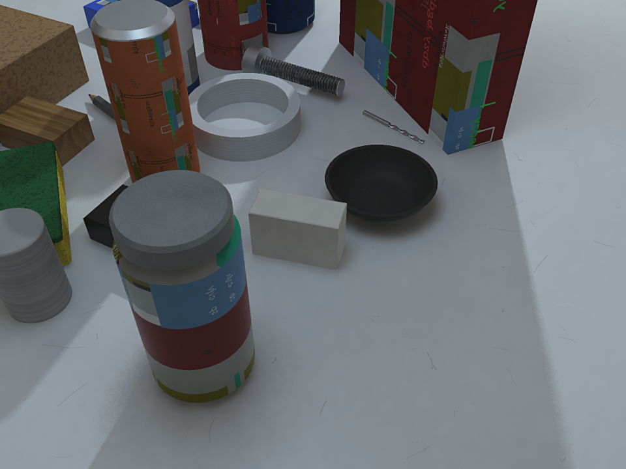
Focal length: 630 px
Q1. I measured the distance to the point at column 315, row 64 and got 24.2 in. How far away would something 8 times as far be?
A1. 193.6 in

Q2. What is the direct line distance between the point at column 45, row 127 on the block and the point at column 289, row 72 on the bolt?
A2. 8.3 in

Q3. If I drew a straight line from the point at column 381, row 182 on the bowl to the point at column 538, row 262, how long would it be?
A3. 5.1 in

